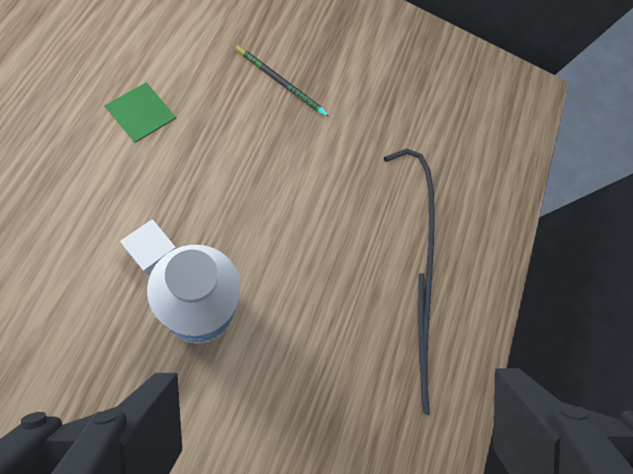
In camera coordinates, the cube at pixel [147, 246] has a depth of 38.7 cm.
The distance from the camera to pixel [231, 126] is 47 cm.
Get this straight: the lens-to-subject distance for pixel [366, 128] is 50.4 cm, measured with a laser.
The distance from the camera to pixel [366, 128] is 50.4 cm.
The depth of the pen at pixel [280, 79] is 49 cm.
